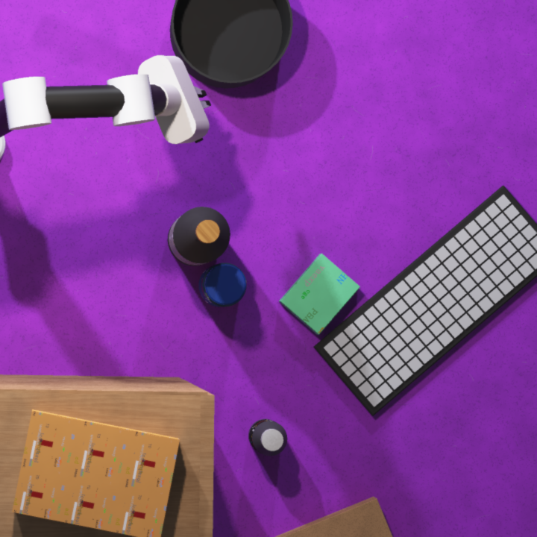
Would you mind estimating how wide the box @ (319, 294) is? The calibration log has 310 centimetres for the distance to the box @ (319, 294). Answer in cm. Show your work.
Distance = 310.0 cm (your figure)
Edges: (298, 317), (340, 269)
Span in pixels = sqrt((340 - 298)^2 + (317 - 269)^2) = 64 px
Focal length ≈ 2160 px
True span = distance * span in pixels / focal length = 310.0 * 64 / 2160 = 9.2 cm
